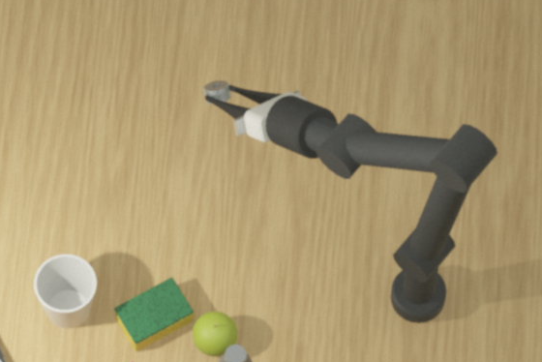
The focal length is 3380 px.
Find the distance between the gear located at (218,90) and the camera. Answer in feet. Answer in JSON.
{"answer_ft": 15.8}

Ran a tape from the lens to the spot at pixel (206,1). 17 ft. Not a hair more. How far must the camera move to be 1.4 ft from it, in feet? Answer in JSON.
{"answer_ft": 15.6}

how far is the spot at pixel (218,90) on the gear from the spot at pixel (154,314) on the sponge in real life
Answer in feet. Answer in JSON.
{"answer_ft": 1.1}

